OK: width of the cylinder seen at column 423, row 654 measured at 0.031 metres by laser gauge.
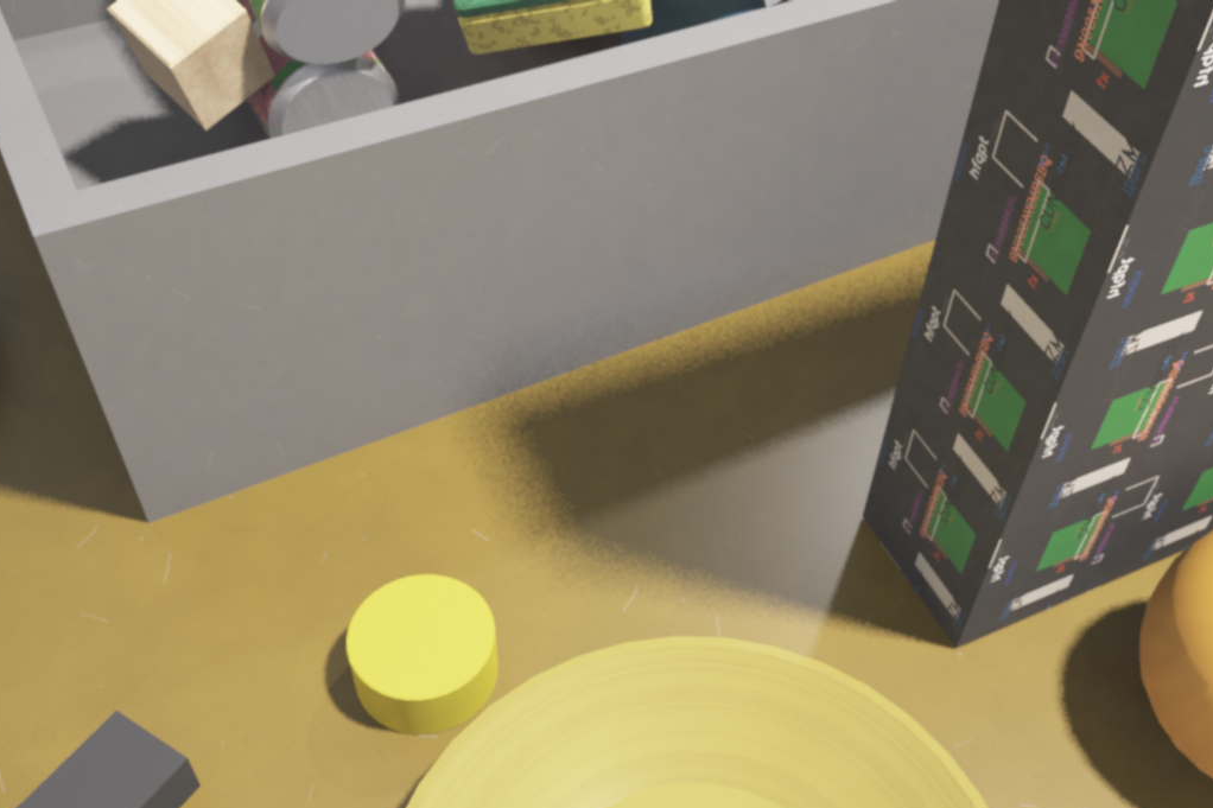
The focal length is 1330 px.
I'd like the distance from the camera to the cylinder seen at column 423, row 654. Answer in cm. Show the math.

Actual span ≈ 3.1 cm, as given
Opposite edges: (353, 672), (493, 636)
Span in pixels = √((493 − 353)² + (672 − 636)²) = 145 px
Depth = focal length × actual span / span in pixels = 1330 × 3.1 / 145 = 28.4 cm
